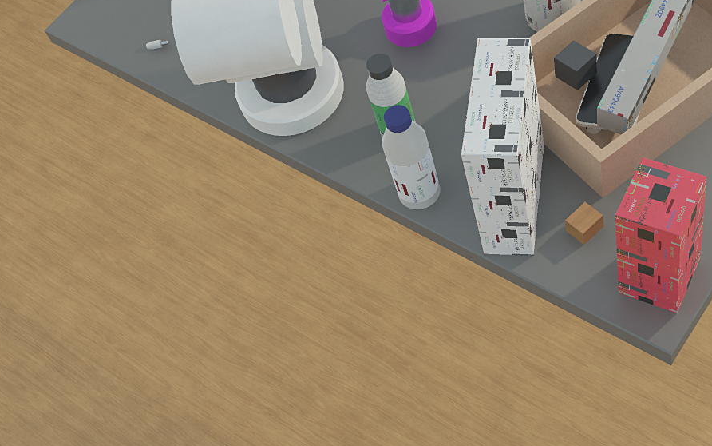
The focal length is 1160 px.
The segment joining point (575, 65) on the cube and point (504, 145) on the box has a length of 27 cm.
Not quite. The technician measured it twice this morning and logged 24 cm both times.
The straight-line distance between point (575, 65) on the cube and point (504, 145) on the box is 24 cm.
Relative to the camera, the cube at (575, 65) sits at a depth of 126 cm.
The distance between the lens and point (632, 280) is 114 cm.
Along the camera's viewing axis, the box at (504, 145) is 107 cm out.
